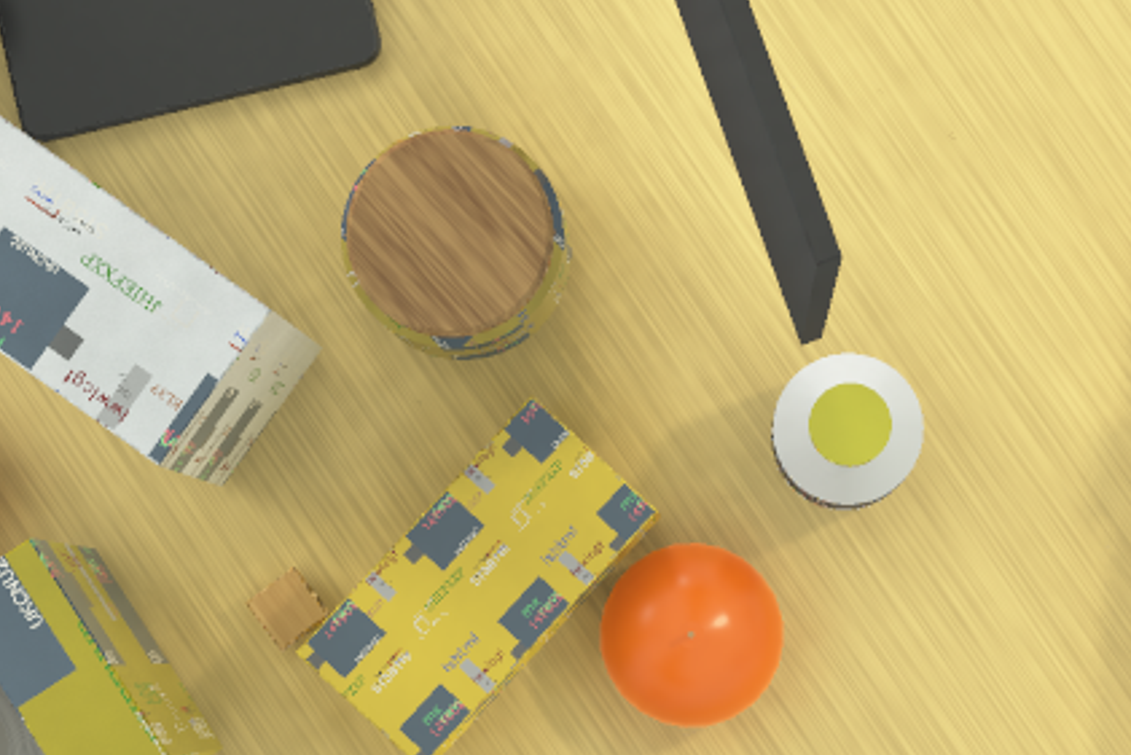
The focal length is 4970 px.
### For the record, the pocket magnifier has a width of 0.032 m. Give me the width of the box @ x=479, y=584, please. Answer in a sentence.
The box @ x=479, y=584 has a width of 0.06 m.

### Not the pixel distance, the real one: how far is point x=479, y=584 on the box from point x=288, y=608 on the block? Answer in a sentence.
A string stretched from point x=479, y=584 on the box to point x=288, y=608 on the block would measure 0.1 m.

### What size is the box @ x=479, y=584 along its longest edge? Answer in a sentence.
The longest visible dimension of the box @ x=479, y=584 is 0.13 m.

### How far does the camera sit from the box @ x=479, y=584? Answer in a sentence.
The z-distance from the camera to the box @ x=479, y=584 is 1.83 m.

